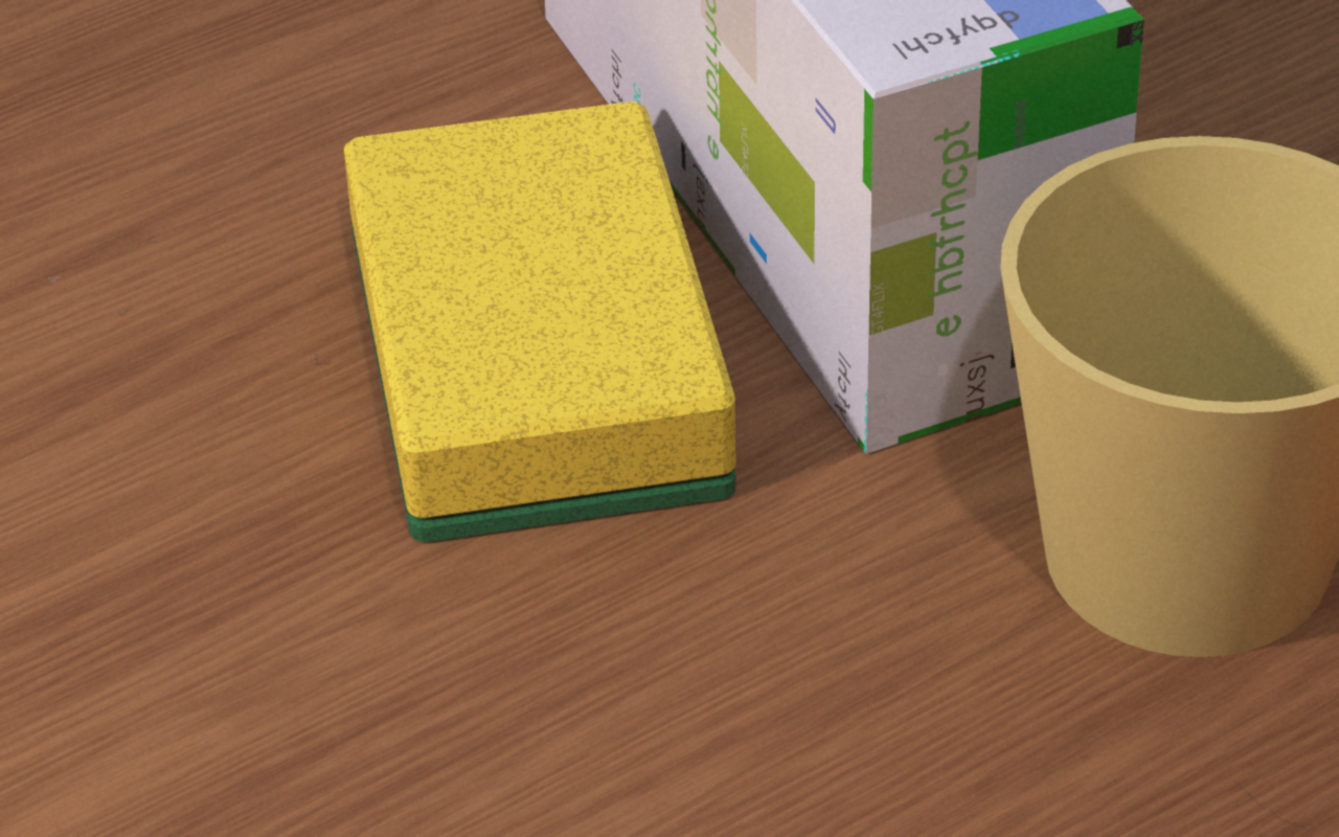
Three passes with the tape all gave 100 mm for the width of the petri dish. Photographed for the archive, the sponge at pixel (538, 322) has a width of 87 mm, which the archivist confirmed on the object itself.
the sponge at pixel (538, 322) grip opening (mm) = 87
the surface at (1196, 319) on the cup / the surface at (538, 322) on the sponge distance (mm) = 169
